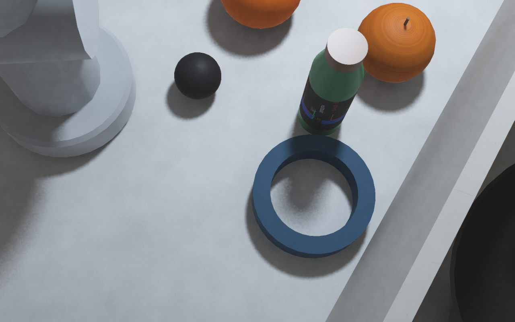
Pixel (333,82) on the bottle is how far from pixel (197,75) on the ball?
130 mm
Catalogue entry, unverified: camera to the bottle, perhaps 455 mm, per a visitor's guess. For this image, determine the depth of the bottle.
463 mm
